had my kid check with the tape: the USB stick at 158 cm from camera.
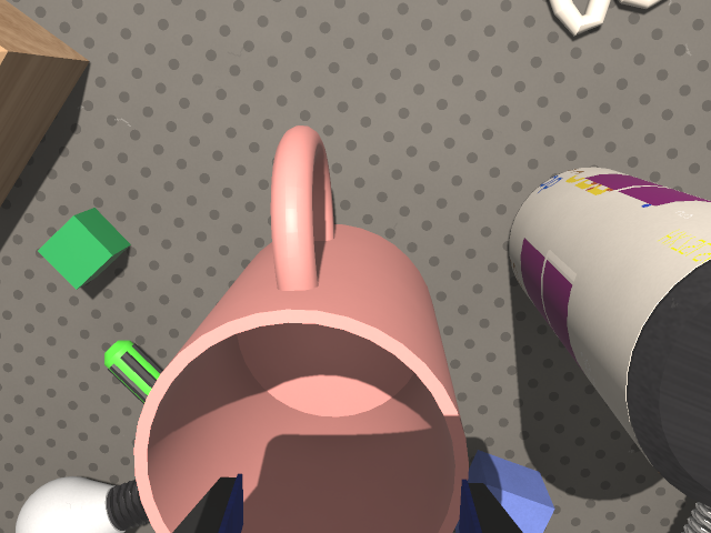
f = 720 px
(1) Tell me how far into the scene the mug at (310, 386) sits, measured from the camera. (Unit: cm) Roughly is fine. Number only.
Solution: 27
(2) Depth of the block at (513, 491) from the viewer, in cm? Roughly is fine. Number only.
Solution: 25
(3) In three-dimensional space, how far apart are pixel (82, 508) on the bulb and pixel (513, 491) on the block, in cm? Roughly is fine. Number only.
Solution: 15
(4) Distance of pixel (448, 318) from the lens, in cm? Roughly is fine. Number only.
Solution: 26
